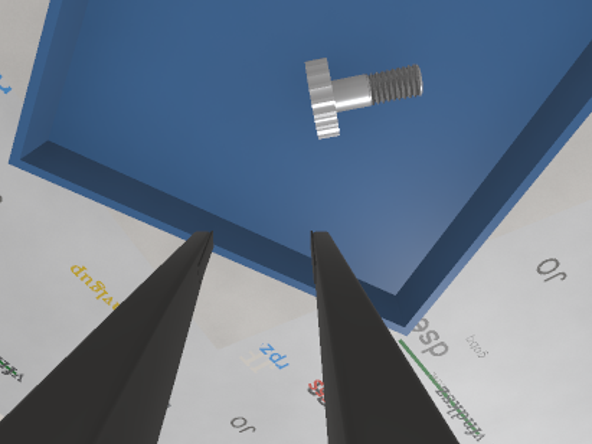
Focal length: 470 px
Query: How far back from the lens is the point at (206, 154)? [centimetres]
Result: 19.8
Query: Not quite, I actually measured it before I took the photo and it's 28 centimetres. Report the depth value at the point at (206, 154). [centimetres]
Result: 28
